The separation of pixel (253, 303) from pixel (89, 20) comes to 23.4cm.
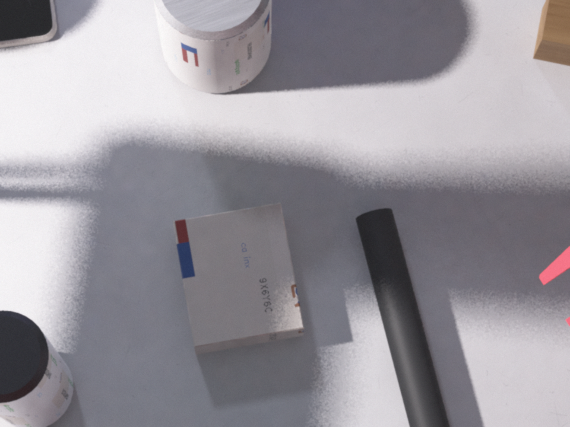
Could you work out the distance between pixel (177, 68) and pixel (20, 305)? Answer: 18.7cm
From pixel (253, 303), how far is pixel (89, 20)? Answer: 23.4cm
